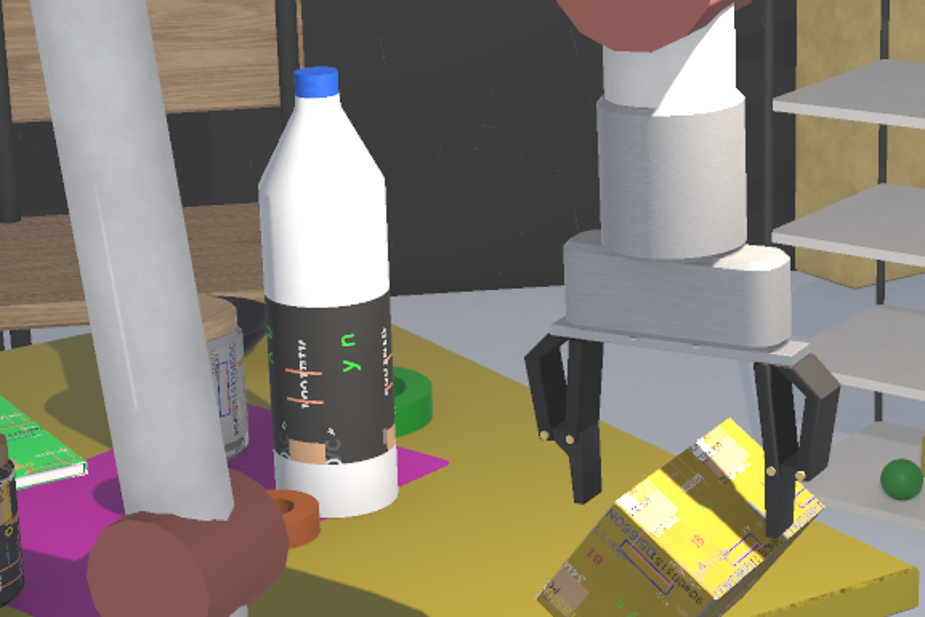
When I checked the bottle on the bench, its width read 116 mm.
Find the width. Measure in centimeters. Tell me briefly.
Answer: The width across the bottle works out to 11.6 cm.
